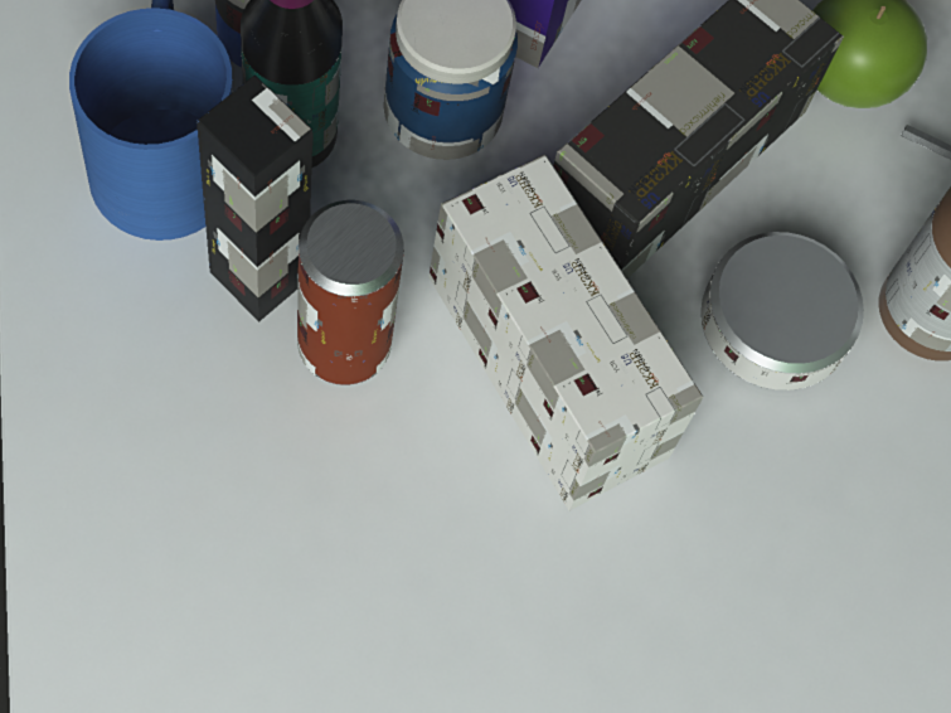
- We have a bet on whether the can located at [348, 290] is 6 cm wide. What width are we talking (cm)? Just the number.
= 5
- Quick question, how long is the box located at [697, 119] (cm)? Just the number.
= 18
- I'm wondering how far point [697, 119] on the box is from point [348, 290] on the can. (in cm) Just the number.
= 23
